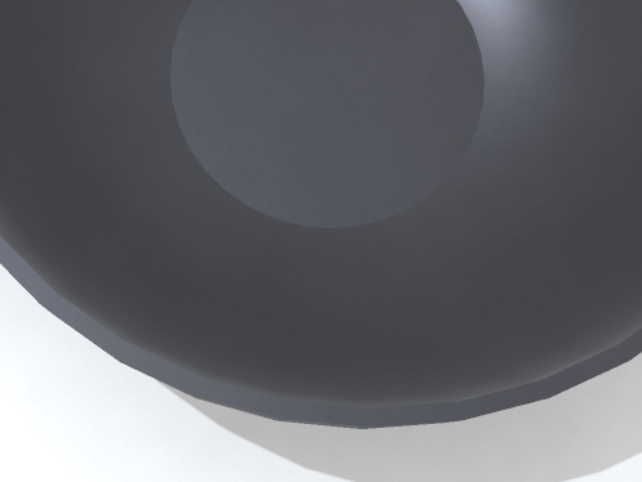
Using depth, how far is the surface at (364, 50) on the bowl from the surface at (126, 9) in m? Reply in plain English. Straight-line distance, the surface at (364, 50) on the bowl to the surface at (126, 9): 0.049 meters.
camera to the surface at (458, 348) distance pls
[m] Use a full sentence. The depth of the surface at (458, 348) is 0.298 meters.
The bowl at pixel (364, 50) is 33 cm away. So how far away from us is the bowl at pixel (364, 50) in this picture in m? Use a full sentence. Relative to the camera, the bowl at pixel (364, 50) sits at a depth of 0.33 meters.
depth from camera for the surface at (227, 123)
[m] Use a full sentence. Measured from the camera, the surface at (227, 123) is 0.324 meters away.
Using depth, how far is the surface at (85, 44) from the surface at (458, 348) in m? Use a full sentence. Going straight from the surface at (85, 44) to the surface at (458, 348) covers 0.094 meters.
